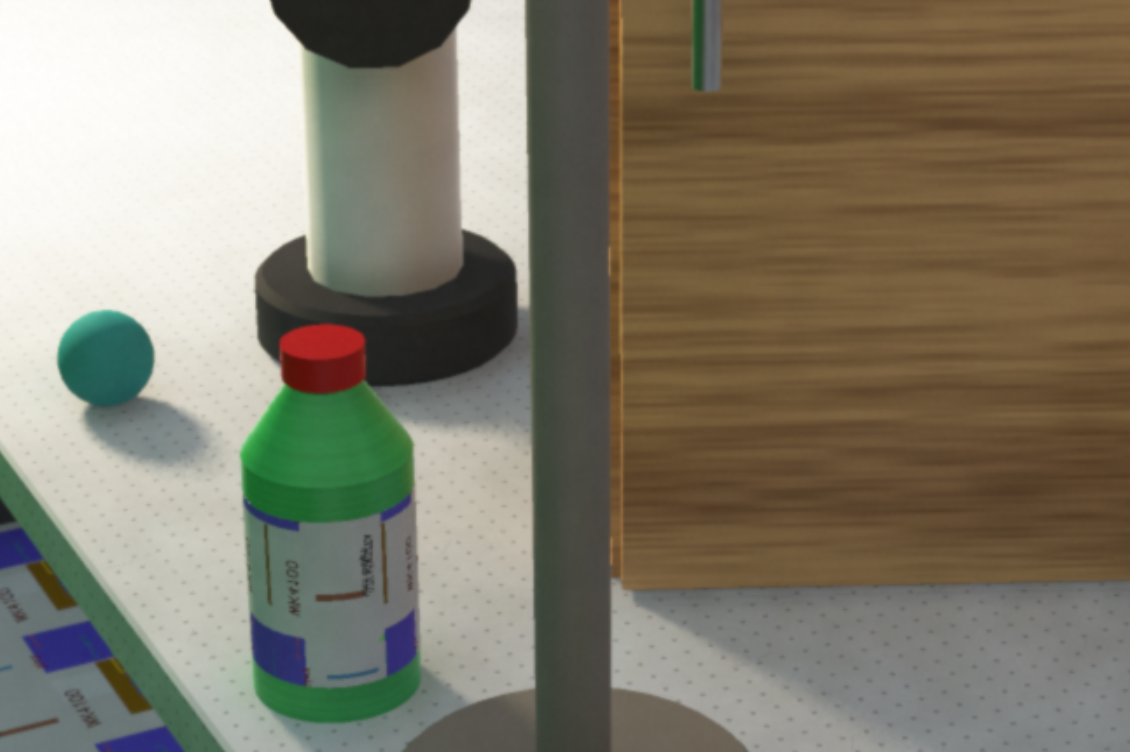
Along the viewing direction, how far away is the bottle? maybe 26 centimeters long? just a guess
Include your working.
Real size ≈ 14.5 cm
Endpoints: (321, 325), (337, 720)
Size in the image = √((337 - 321)² + (720 - 325)²) = 395 px
Focal length ≈ 2980 px
Distance = focal length · real size / size in the image = 2980 · 14.5 / 395 = 109.4 cm
